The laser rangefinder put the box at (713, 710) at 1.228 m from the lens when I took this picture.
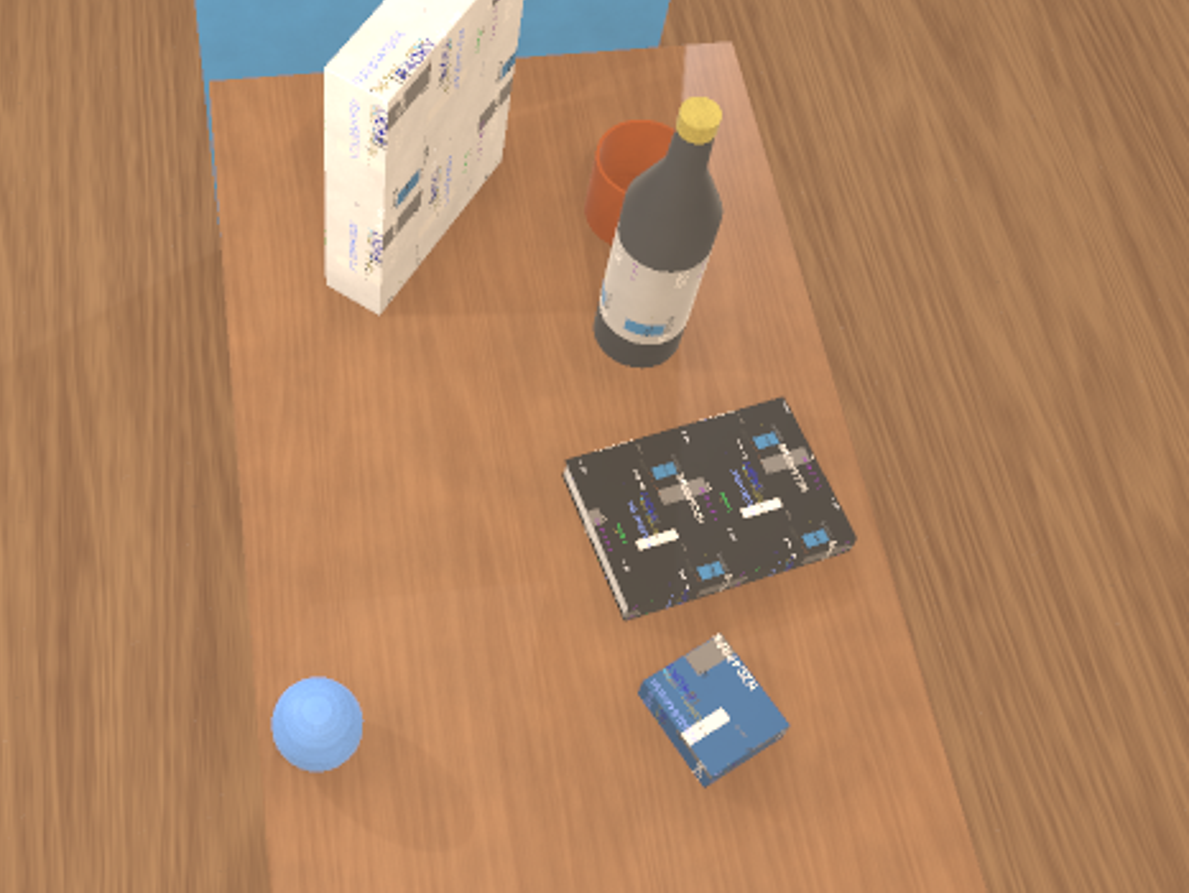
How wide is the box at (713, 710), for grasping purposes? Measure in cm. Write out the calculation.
Distance = 122.8 cm (given)
Endpoints: (669, 739), (753, 680)
Apparent size = √((753 − 669)² + (739 − 680)²) = 103 px
Focal length ≈ 1660 px
Physical size = distance × apparent size / focal length = 122.8 × 103 / 1660 = 7.6 cm
